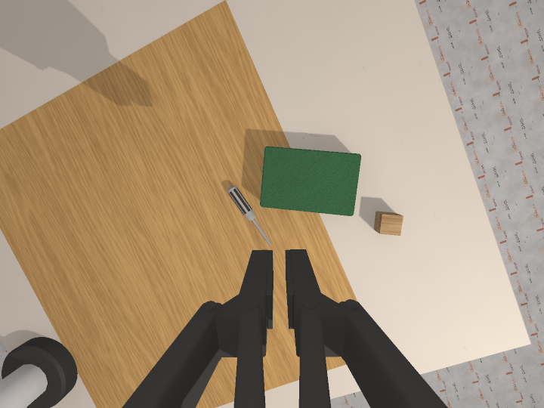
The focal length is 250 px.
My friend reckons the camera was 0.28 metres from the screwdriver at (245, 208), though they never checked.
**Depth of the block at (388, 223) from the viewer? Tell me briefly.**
0.255 metres, roughly.

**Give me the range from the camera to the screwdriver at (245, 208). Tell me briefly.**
Its depth is about 0.276 metres.

